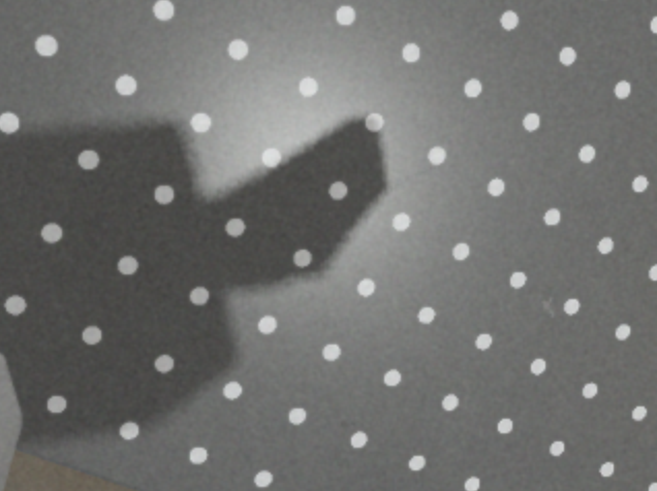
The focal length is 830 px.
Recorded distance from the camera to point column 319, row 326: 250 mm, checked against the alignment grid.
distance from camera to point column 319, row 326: 250 mm
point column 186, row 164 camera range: 226 mm
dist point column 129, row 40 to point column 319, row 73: 52 mm
